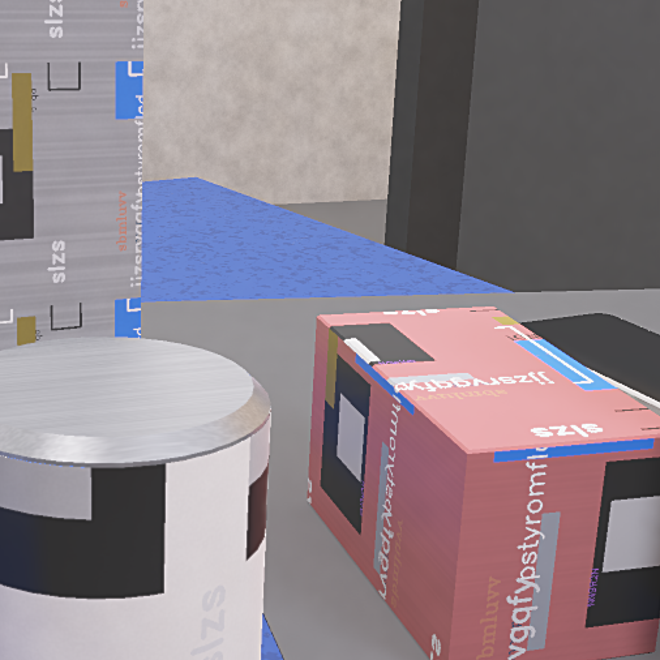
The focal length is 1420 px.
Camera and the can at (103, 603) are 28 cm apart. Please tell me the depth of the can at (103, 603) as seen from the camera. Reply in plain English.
28 cm from the camera.

